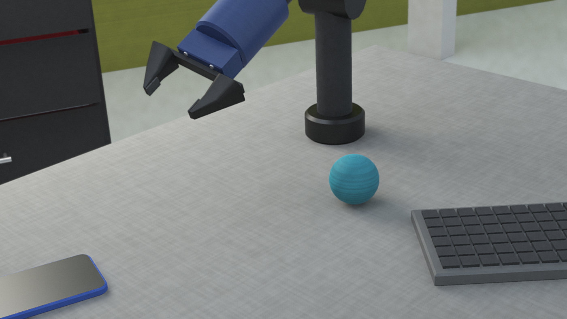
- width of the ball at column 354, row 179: 0.055m.
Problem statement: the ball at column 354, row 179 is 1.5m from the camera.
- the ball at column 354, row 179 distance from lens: 1.5m.
